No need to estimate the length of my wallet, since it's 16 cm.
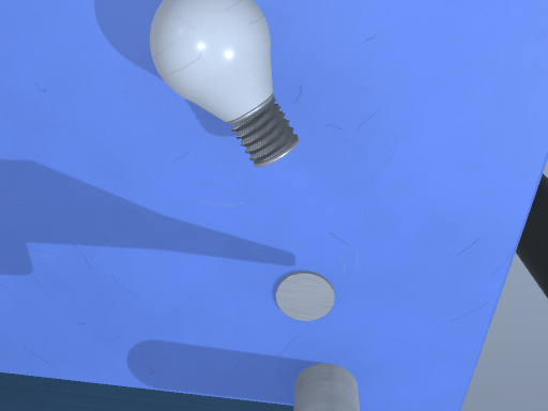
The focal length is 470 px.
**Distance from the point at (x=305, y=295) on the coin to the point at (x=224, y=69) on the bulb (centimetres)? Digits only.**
10.2

